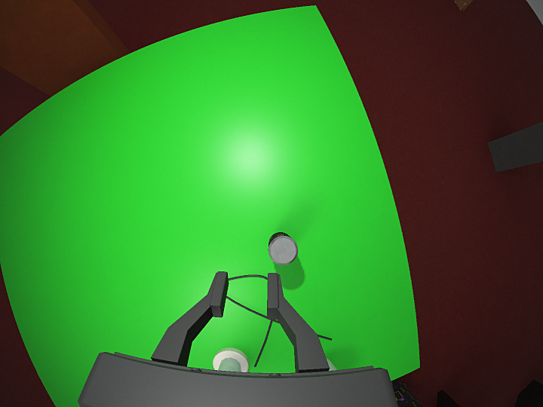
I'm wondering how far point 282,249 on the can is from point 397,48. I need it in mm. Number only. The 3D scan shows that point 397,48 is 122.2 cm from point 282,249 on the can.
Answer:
1222
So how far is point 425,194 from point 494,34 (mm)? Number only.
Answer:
1512
